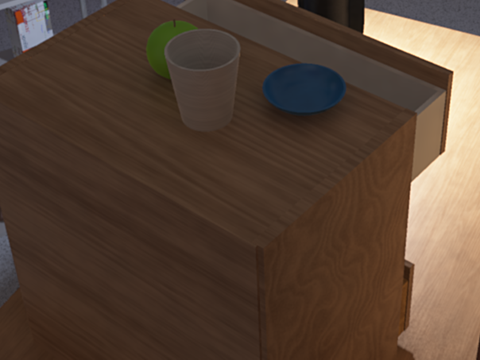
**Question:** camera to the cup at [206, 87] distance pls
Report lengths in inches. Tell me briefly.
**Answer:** Depth: 46.6 inches.

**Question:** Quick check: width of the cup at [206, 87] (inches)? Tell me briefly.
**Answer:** Close to 3 inches.

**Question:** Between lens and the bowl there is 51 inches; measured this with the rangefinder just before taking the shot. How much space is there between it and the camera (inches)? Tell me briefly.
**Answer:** That's 51 inches.

